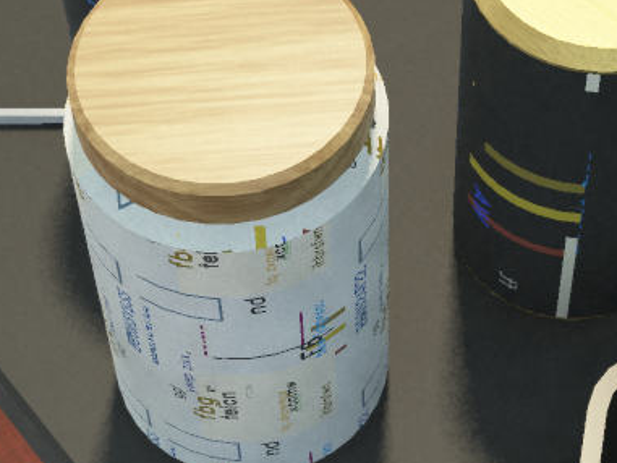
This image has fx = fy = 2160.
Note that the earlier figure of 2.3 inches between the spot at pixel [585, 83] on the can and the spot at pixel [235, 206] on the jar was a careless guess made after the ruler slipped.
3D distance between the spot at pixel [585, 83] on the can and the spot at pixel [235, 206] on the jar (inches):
3.7
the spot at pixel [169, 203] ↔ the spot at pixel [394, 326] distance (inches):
5.8
